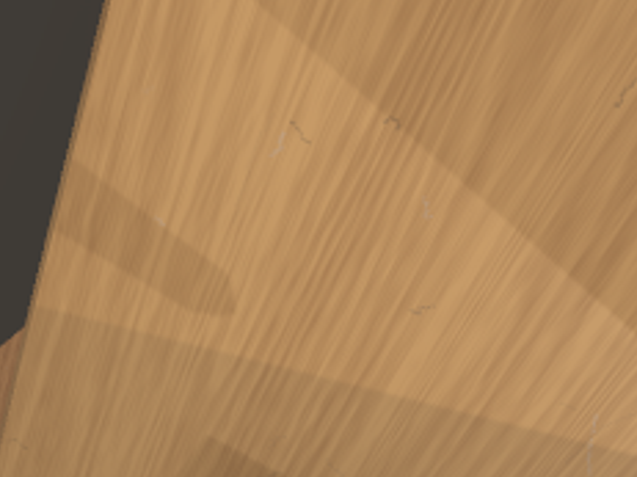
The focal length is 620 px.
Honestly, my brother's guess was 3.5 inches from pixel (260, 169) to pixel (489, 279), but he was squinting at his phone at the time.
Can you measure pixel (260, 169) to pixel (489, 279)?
Roughly 2.4 inches.
